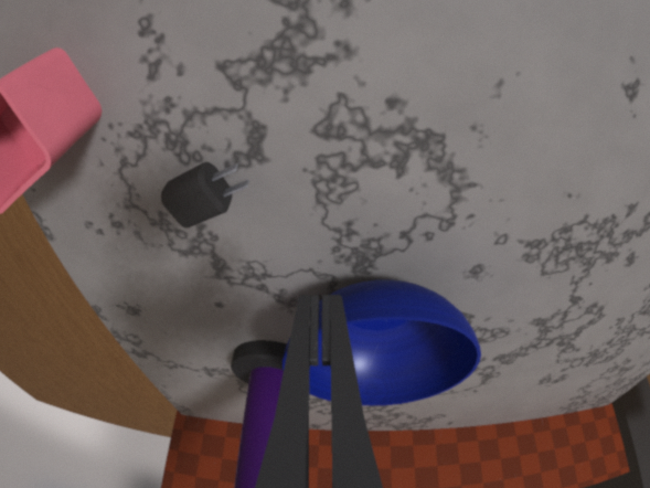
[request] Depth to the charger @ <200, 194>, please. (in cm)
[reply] The charger @ <200, 194> has a depth from the camera of 20 cm.
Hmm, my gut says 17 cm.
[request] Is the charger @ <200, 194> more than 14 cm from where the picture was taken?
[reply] Yes
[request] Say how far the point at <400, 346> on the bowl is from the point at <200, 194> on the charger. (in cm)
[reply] Straight-line distance, the point at <400, 346> on the bowl to the point at <200, 194> on the charger: 23 cm.
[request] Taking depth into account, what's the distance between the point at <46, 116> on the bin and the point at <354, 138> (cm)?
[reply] Straight-line distance, the point at <46, 116> on the bin to the point at <354, 138>: 17 cm.
